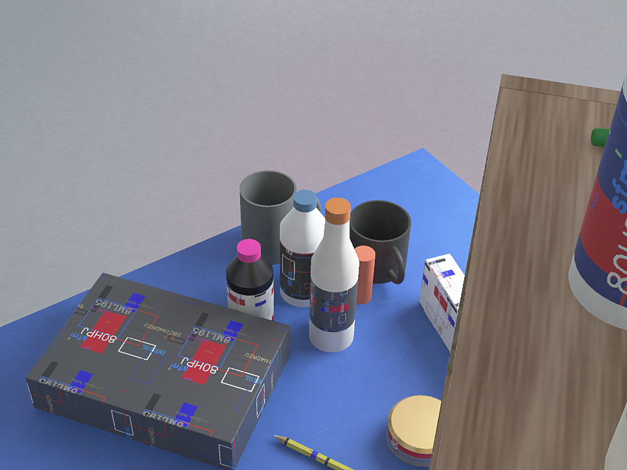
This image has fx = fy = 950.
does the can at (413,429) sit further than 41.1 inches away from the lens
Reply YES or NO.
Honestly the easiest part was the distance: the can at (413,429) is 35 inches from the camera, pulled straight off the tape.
NO.
